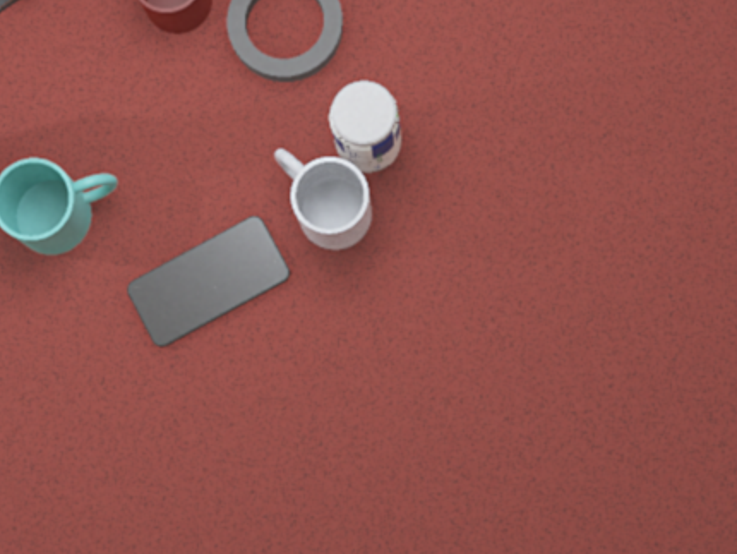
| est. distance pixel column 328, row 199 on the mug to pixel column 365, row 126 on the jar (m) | 0.13 |
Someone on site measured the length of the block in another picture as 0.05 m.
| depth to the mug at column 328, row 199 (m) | 1.72 |
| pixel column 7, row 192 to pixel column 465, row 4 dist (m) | 0.47 |
